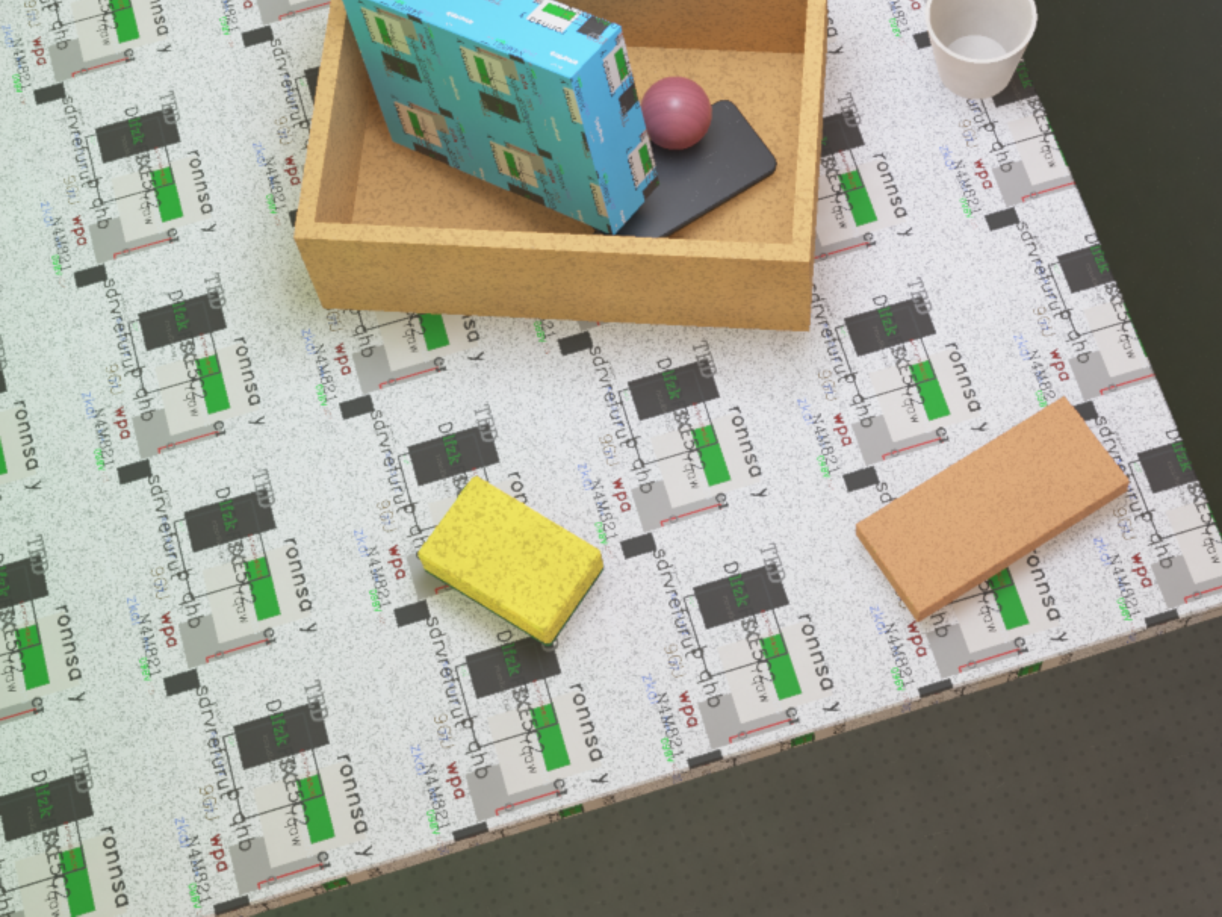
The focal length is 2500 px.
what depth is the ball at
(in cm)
191 cm
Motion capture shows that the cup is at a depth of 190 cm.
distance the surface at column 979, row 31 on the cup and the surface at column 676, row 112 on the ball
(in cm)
26 cm
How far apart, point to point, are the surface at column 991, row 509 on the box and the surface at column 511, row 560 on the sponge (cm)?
33 cm
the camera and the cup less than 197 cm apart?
yes
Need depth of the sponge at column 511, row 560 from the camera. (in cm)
171 cm
